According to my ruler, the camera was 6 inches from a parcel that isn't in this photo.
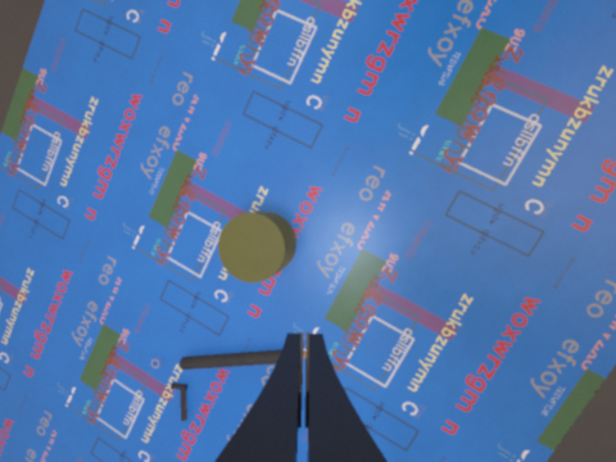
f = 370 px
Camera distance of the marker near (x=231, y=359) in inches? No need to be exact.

14 inches

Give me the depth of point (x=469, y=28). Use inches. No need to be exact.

12 inches

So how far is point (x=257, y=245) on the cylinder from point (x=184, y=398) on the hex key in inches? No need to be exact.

8 inches

